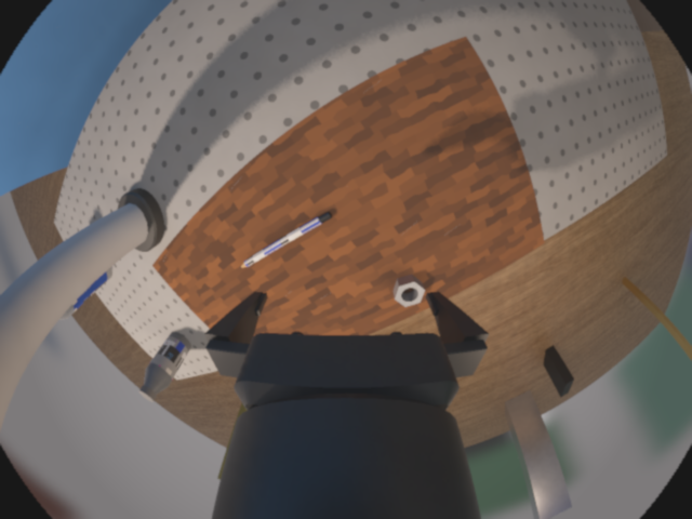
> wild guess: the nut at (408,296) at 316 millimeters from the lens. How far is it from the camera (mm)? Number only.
289
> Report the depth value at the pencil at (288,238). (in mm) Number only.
258
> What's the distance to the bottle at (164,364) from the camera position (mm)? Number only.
304
